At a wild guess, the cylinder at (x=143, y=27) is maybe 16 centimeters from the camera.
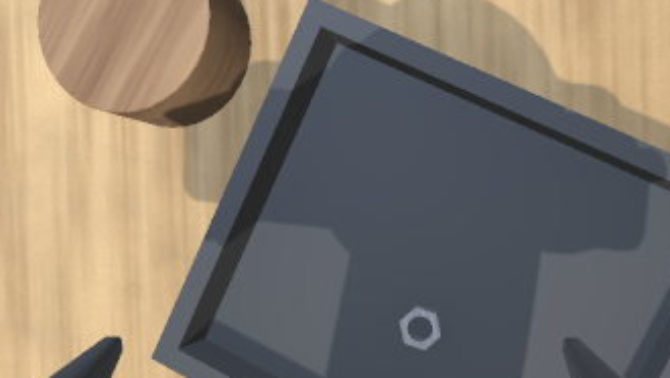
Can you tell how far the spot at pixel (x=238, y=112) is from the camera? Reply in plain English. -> Looks like 25.2 centimeters.
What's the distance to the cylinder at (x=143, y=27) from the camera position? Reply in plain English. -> Somewhere near 22.4 centimeters.
